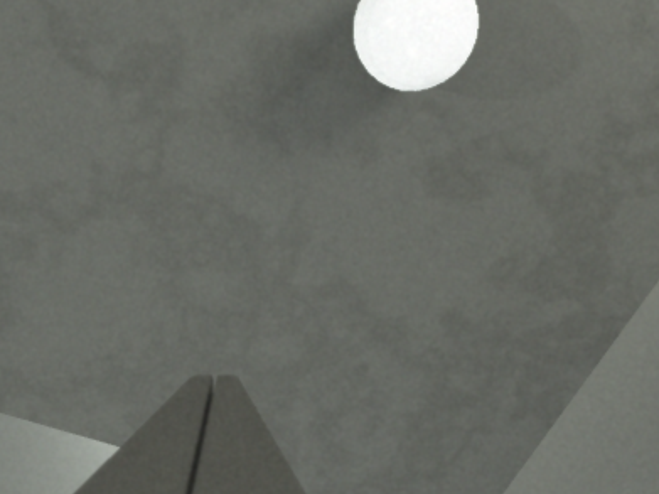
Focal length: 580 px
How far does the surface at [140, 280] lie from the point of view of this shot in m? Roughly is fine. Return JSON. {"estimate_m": 0.25}
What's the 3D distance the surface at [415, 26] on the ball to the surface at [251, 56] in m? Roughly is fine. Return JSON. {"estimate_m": 0.07}
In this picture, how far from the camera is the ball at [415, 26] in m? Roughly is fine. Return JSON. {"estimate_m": 0.18}
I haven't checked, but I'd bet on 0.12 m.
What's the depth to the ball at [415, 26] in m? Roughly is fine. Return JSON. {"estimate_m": 0.18}
